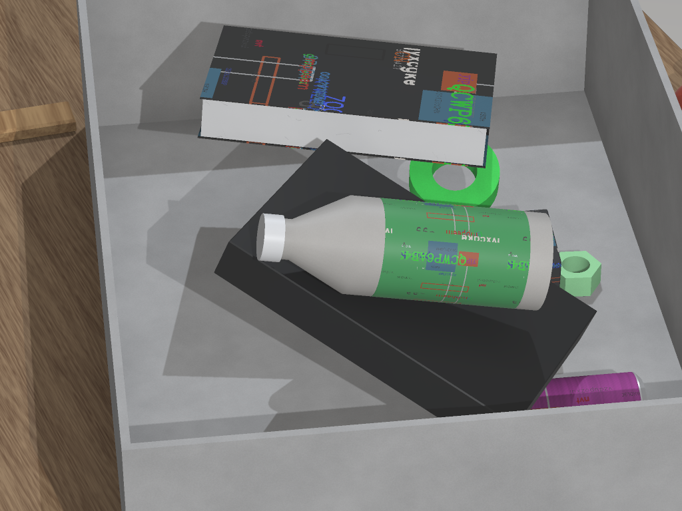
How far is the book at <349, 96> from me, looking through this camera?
Roughly 2.03 meters
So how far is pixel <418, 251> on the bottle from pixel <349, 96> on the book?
Roughly 0.23 meters
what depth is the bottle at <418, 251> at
Roughly 1.84 meters
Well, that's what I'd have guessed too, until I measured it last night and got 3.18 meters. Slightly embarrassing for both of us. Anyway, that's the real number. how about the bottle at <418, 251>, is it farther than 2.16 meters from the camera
Yes
